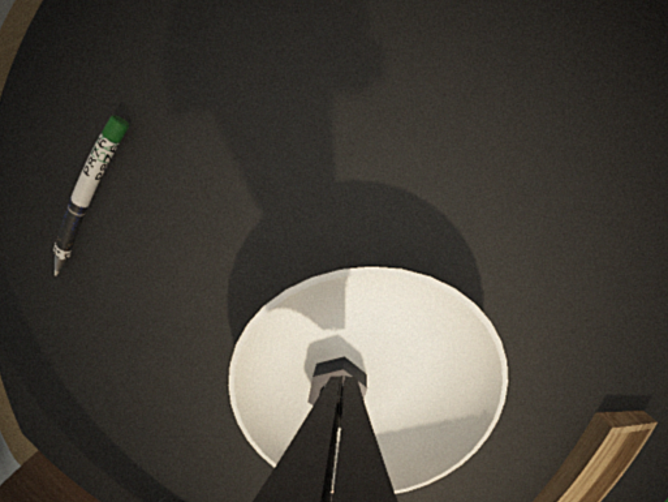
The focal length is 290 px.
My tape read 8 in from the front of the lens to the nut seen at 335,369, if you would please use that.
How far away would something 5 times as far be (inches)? 40 in
